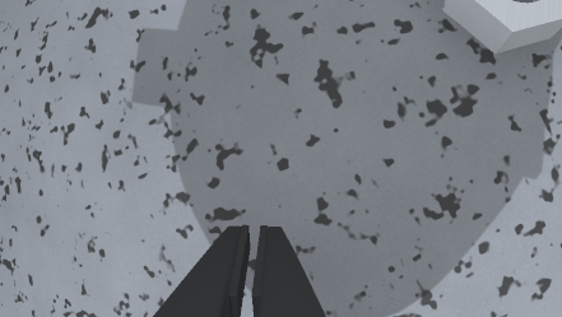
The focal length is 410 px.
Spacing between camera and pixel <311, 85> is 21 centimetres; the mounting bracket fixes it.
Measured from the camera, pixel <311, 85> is 21 centimetres away.
